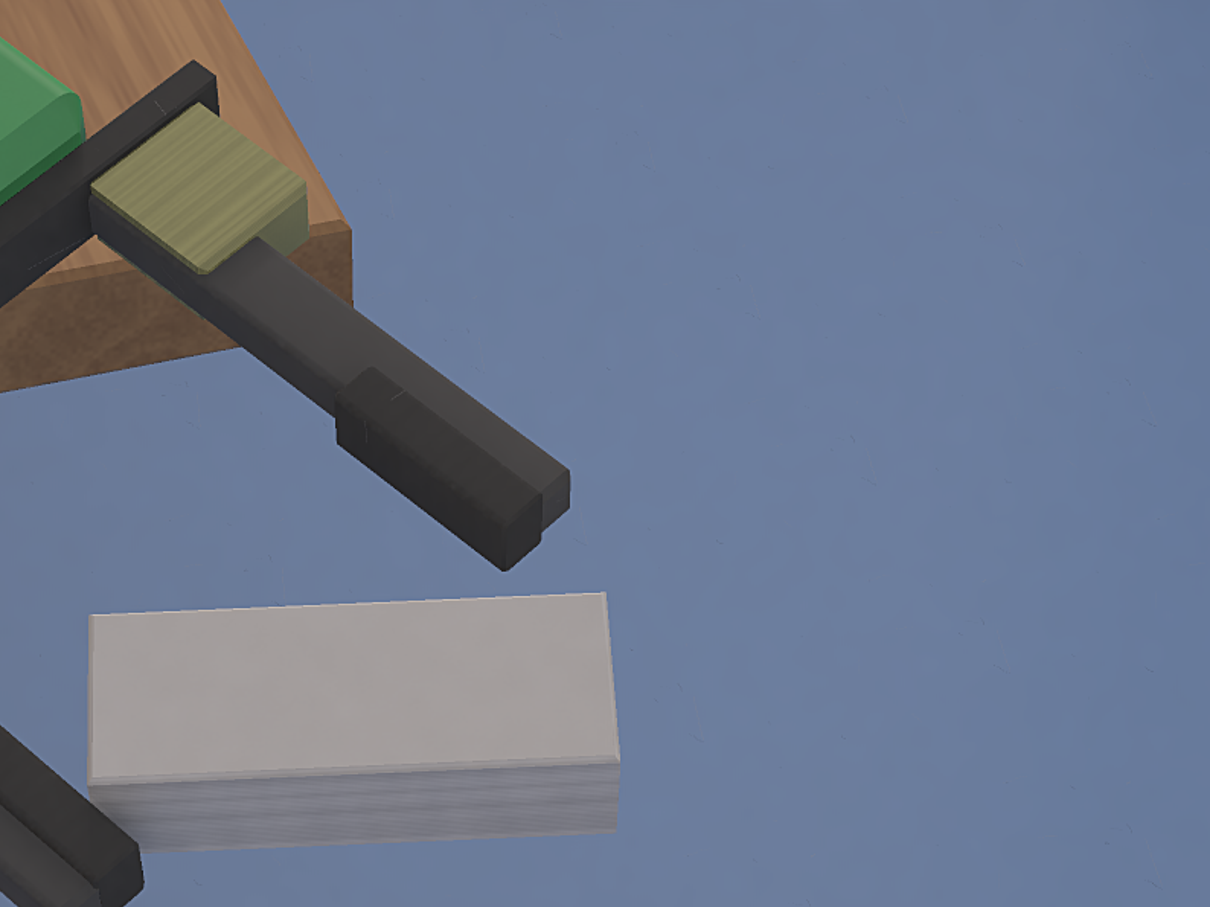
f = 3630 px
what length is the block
I make the block about 7.1 cm.

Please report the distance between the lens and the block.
Estimated at 48.9 cm.

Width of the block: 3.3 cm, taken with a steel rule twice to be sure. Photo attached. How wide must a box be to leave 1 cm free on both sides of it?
That would be 5.3 cm.

